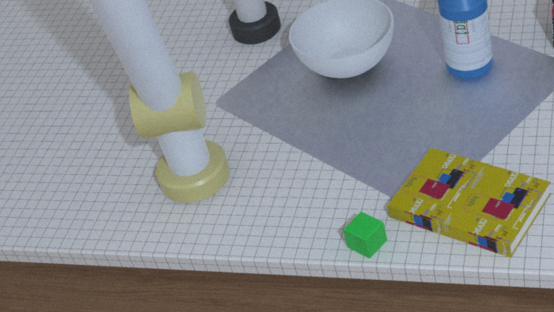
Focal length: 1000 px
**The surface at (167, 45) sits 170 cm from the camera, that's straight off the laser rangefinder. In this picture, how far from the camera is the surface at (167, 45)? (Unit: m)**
1.7 m

